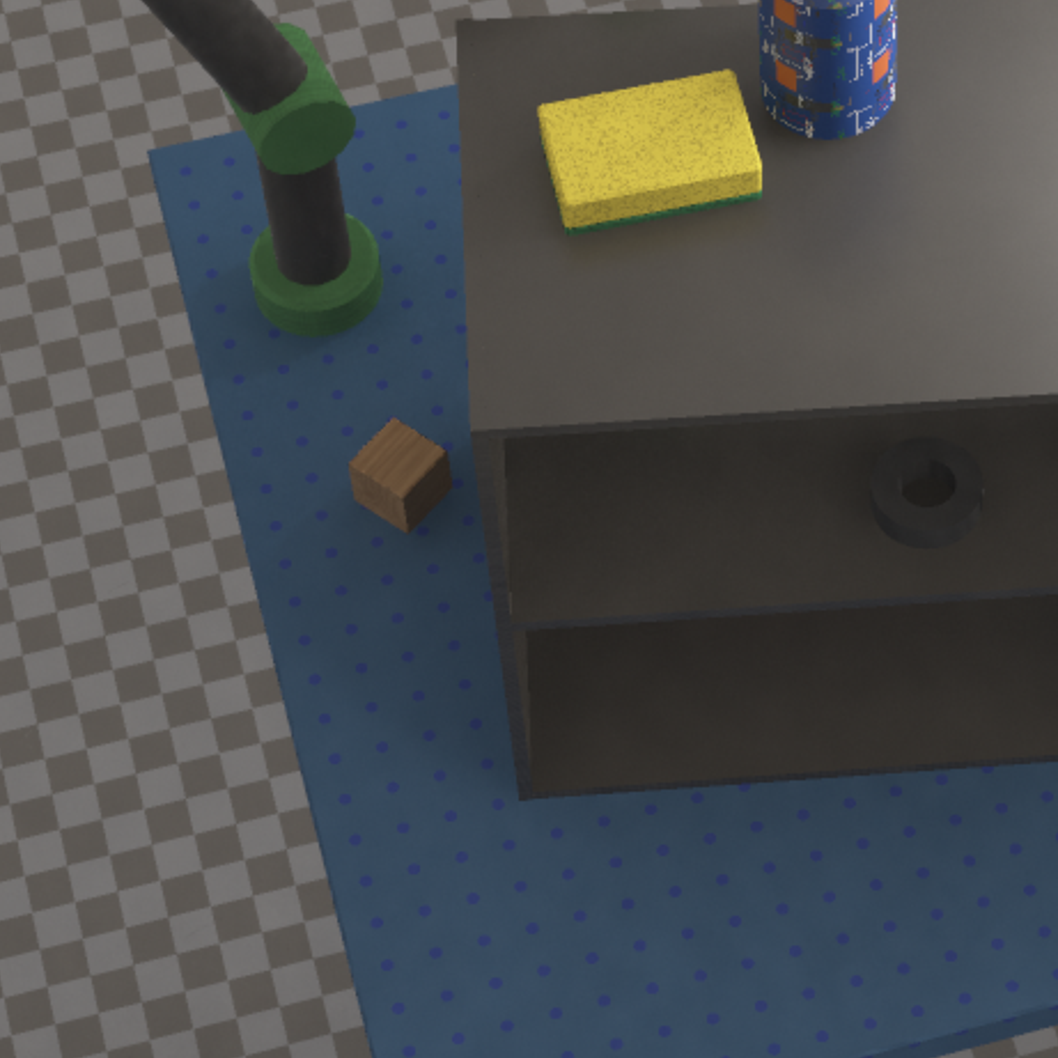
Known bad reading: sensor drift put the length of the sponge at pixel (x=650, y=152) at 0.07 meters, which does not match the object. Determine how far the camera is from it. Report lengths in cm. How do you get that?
Physical size ≈ 10.7 cm
Opposite edges: (550, 171), (750, 133)
Size in pixels = √((750 - 550)² + (171 - 133)²) = 204 px
Focal length ≈ 4270 px
Distance from the camera = focal length · physical size / size in pixels = 4270 · 10.7 / 204 = 224.0 cm
